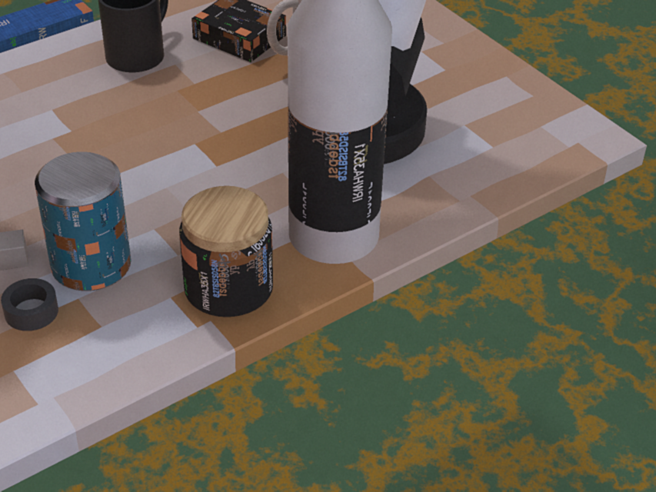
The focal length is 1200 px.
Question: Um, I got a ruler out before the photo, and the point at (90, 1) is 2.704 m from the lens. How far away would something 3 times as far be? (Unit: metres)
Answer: 8.112 m

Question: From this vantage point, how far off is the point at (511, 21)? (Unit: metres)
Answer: 2.675 m

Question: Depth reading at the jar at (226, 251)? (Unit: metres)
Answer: 0.889 m

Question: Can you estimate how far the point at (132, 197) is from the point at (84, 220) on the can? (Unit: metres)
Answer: 0.142 m

